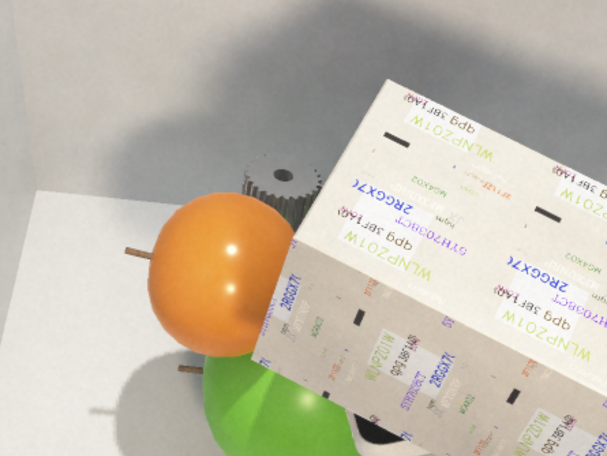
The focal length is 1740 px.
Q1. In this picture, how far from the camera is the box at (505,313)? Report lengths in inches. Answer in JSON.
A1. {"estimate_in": 20.2}

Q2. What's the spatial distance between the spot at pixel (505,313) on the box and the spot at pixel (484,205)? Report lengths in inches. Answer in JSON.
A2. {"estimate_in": 1.5}

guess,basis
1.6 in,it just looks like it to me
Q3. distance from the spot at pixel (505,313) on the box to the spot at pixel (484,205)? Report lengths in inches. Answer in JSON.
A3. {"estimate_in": 1.5}

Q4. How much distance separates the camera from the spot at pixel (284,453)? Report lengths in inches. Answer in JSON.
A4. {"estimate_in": 25.7}

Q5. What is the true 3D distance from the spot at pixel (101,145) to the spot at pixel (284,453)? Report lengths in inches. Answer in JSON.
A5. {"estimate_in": 6.9}

